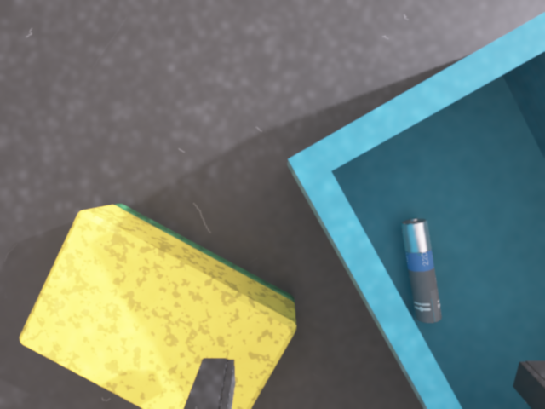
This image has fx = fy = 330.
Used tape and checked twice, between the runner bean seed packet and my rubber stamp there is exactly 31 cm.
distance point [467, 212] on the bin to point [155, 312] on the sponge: 13.8 cm
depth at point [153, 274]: 12.8 cm
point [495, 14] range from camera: 14.2 cm
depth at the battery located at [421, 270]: 14.1 cm
